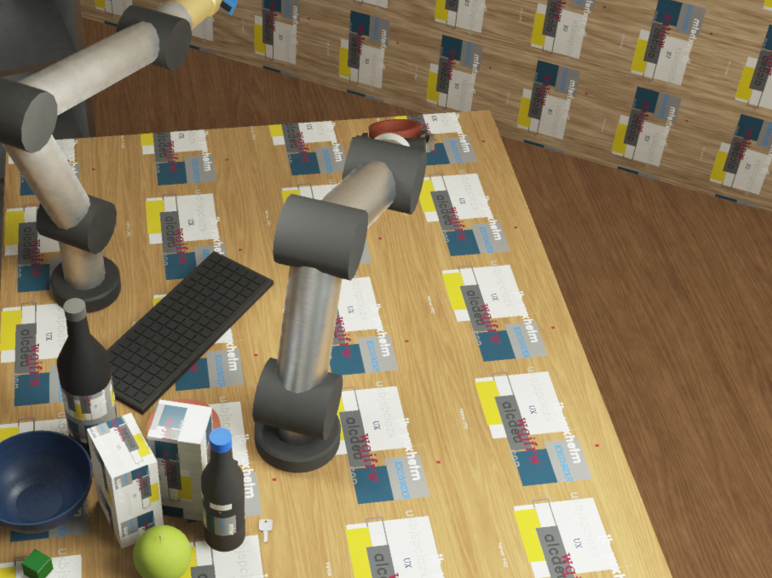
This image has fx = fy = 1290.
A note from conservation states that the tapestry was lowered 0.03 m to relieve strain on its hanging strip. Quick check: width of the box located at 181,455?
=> 0.07 m
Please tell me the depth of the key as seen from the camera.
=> 1.9 m
